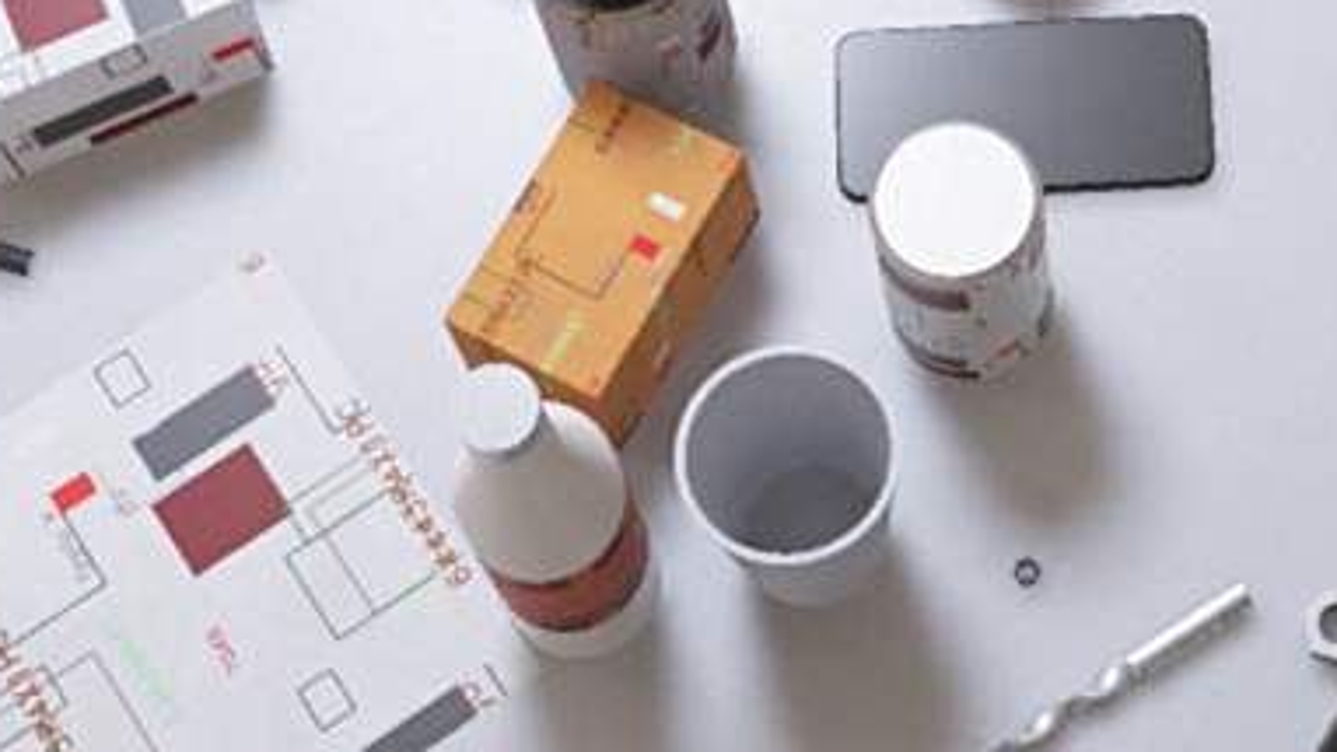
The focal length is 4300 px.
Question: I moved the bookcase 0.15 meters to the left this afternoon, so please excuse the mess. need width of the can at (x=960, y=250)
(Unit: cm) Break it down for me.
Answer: Distance from the camera ≈ 160.0 cm
Endpoints: (876, 259), (1043, 241)
Apparent size = √((1043 − 876)² + (259 − 241)²) = 168 px
Physical size = distance from the camera × apparent size ÷ focal length = 160.0 × 168 ÷ 4300 = 6.3 cm
